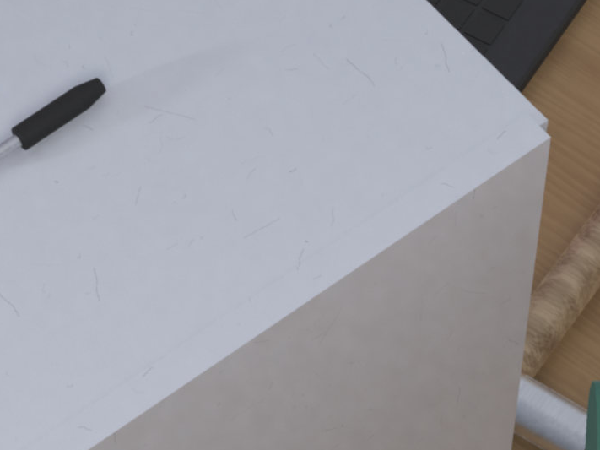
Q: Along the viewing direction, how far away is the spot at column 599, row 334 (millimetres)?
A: ~1175 millimetres.
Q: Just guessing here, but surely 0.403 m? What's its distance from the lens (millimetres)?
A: ~1175 millimetres.
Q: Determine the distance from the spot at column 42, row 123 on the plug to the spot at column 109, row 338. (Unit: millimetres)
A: ~71 millimetres.
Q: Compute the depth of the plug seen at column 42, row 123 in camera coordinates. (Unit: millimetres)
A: ~685 millimetres.
